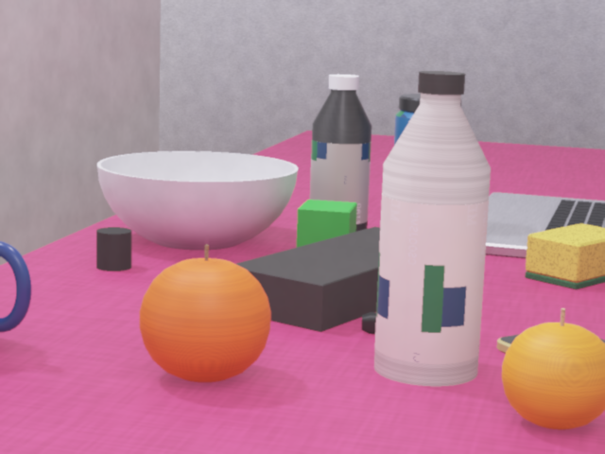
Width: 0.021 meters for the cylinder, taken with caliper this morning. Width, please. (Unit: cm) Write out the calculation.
Real size = 2.1 cm (given)
So the width is 2.1 cm.
